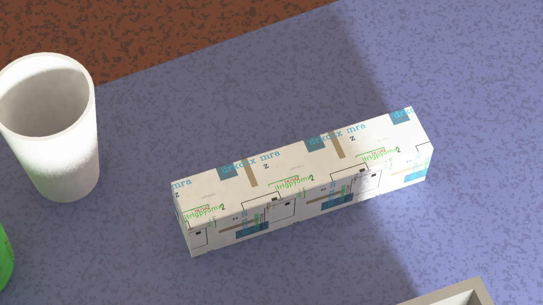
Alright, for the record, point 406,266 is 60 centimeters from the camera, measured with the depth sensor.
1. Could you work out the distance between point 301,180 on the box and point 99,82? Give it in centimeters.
74.9
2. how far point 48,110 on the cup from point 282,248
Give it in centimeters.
15.5
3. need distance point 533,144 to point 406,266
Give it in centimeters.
11.6
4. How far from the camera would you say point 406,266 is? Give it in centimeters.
60
